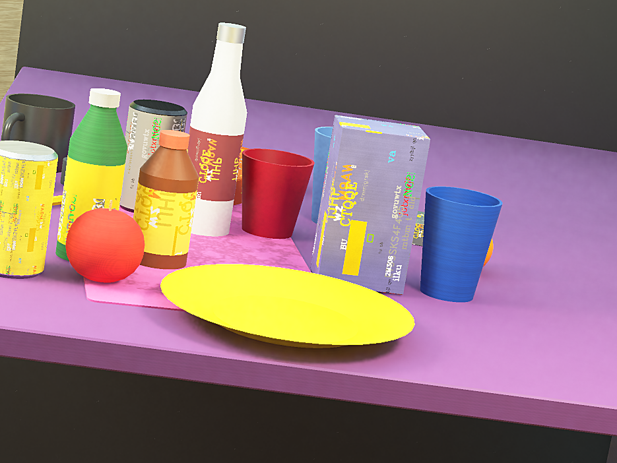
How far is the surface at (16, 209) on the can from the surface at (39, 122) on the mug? 1.5 ft.
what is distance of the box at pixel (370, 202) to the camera 6 ft.
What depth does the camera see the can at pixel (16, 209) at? 5.5 ft.
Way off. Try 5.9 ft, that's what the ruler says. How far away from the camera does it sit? 5.9 ft.
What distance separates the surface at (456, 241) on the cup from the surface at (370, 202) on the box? 0.3 ft.
